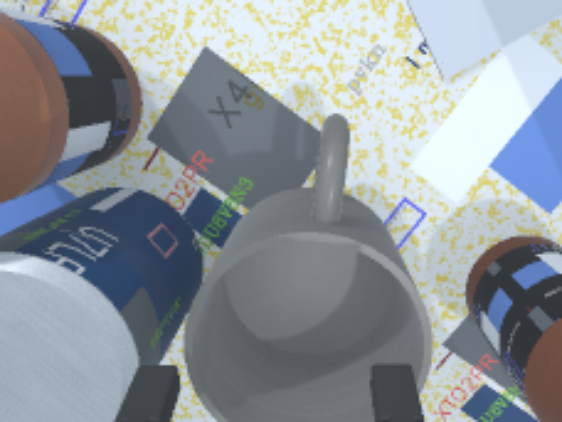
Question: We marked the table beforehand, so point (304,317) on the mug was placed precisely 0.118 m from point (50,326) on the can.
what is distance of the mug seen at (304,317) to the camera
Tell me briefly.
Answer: 0.239 m.

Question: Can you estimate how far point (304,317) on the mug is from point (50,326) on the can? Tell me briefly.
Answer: According to the information above, 0.118 m.

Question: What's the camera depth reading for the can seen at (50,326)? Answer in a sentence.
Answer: The depth is 0.145 m.

